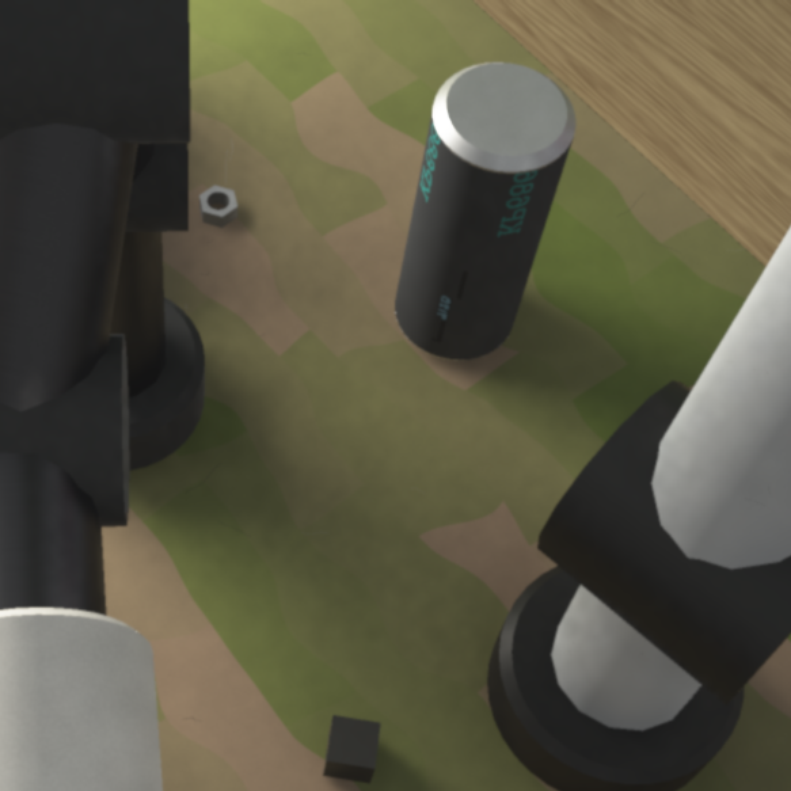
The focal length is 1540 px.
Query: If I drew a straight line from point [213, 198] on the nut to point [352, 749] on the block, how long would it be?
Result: 274 mm
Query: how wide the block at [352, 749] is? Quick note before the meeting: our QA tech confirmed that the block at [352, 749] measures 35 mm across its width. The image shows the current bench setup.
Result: 35 mm
